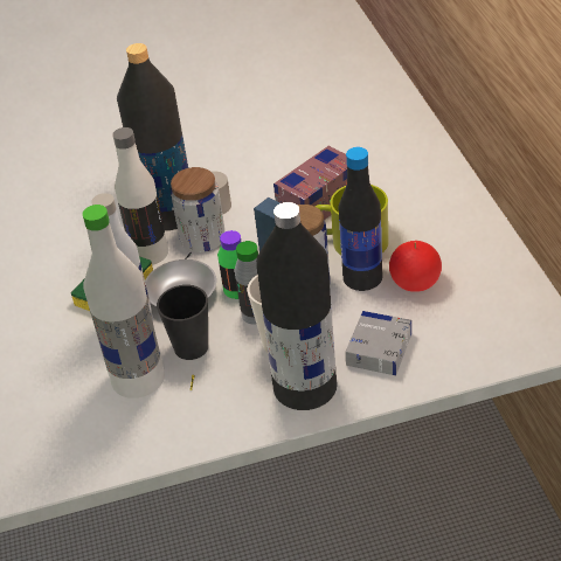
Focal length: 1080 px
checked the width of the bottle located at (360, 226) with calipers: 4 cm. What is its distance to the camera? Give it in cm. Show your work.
Physical size ≈ 4.0 cm (as stated)
Edges: (339, 219), (380, 218)
Size in the image = √((380 - 339)² + (219 - 218)²) = 41 px
Depth = focal length · physical size / size in the image = 1080 · 4.0 / 41 = 105.4 cm
